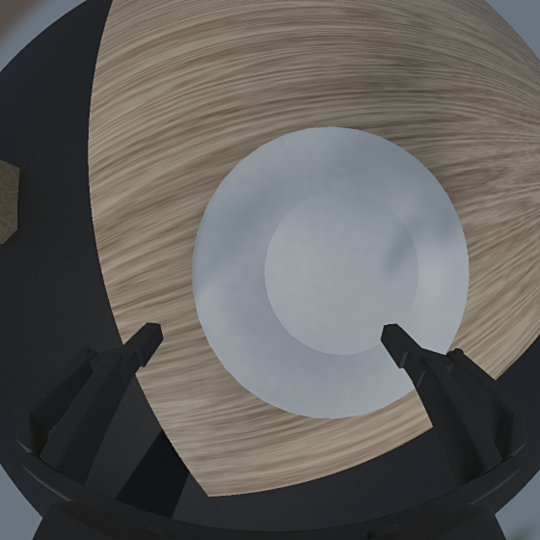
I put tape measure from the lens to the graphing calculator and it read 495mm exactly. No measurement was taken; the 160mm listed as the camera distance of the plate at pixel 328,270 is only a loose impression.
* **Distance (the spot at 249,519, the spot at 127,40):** 1959mm
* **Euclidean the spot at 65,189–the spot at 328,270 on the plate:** 1462mm
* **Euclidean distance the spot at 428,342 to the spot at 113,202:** 239mm
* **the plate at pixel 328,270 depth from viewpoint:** 138mm
